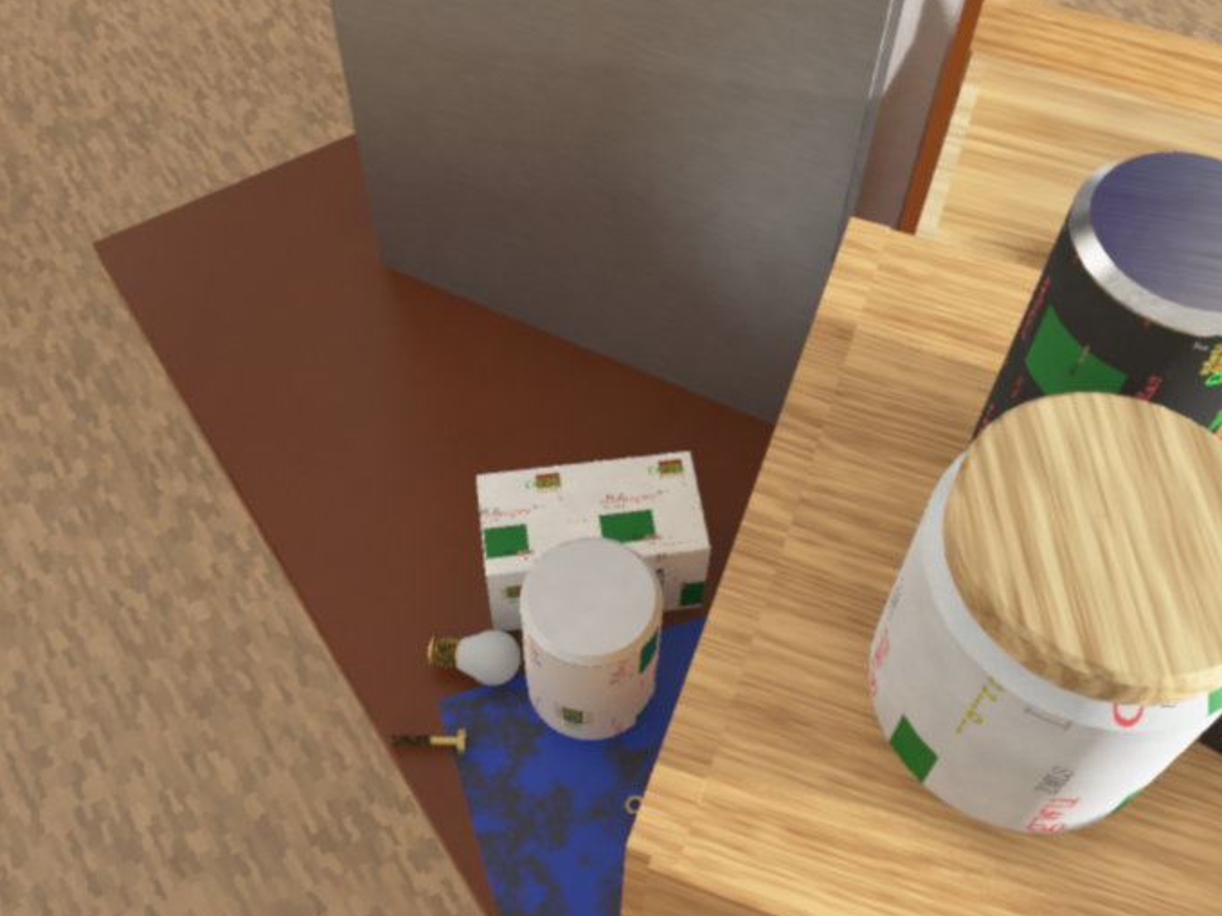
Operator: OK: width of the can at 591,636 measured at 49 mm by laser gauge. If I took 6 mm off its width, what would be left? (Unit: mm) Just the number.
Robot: 43
